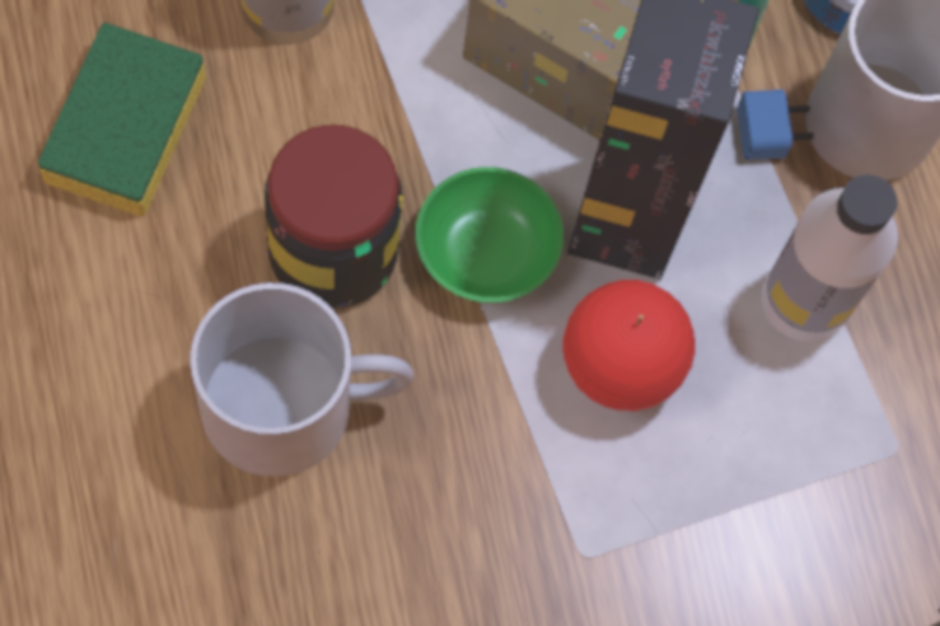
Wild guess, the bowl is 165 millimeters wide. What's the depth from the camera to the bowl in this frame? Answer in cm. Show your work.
Actual size ≈ 8.7 cm
Edges: (438, 183), (538, 284)
Apparent size = √((538 − 438)² + (284 − 183)²) = 142 px
Focal length ≈ 1890 px
Depth = focal length × actual size / apparent size = 1890 × 8.7 / 142 = 115.8 cm
